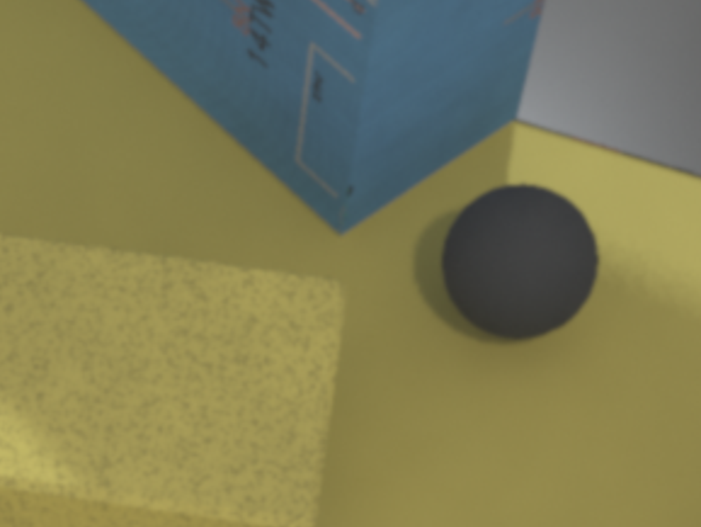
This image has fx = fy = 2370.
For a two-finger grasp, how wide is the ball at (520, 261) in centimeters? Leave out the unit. 3.9
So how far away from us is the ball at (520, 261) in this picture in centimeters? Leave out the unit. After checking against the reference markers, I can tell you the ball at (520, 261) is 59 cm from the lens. 59
